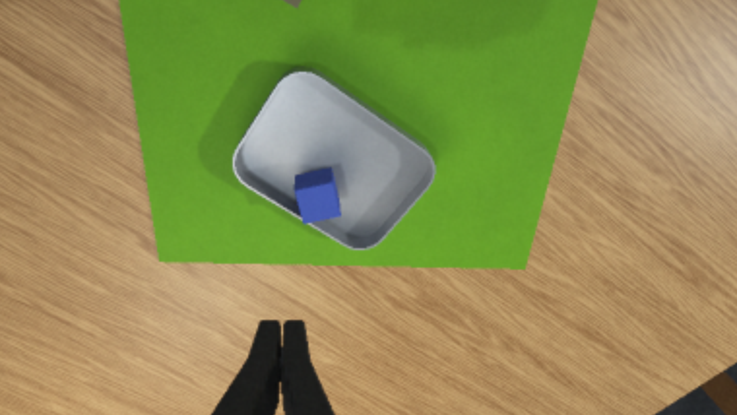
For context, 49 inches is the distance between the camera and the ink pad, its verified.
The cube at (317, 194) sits 17.4 inches from the camera.
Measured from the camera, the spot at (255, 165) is 18.1 inches away.
